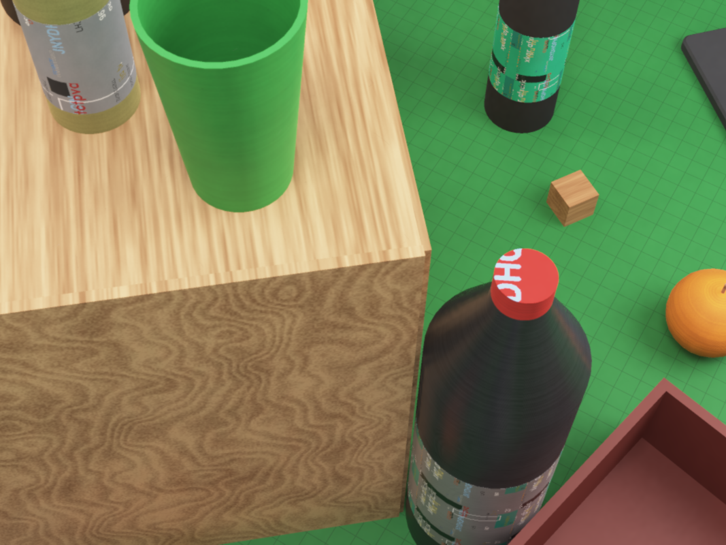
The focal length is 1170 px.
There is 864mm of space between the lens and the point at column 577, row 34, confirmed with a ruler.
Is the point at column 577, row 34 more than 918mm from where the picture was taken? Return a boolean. False
